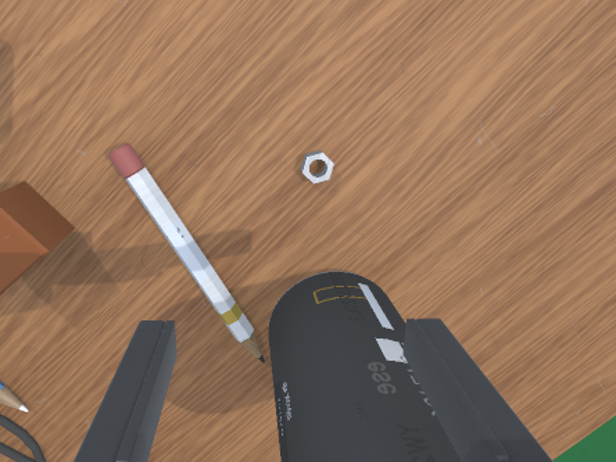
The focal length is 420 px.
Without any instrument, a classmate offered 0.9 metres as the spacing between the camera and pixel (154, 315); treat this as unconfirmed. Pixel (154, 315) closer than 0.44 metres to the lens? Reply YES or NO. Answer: YES
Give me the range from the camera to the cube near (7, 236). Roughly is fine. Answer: ~0.16 metres
